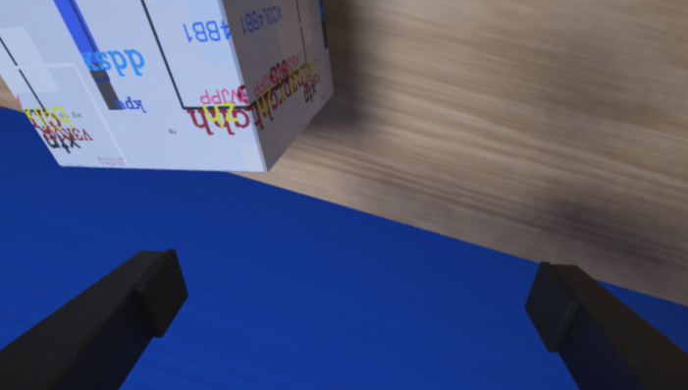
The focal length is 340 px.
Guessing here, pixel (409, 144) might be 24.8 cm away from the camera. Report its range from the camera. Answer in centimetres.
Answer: 19.2 cm.
